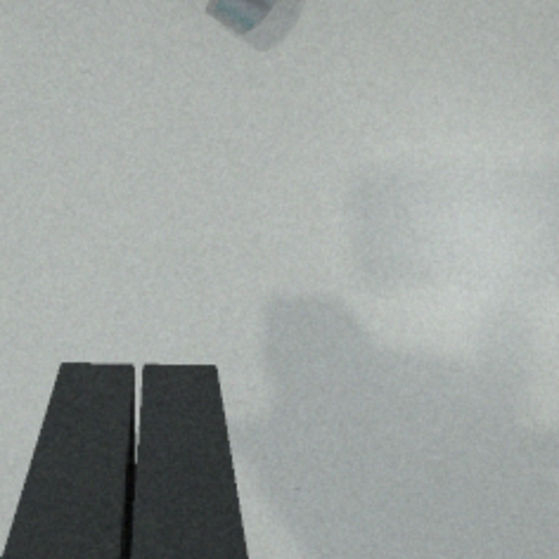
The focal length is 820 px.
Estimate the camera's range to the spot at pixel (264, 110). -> Roughly 19.5cm.
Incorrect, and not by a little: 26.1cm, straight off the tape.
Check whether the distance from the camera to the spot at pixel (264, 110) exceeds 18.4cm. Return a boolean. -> true
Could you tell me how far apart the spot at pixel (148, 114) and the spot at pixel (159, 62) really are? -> It comes to 1.8cm.
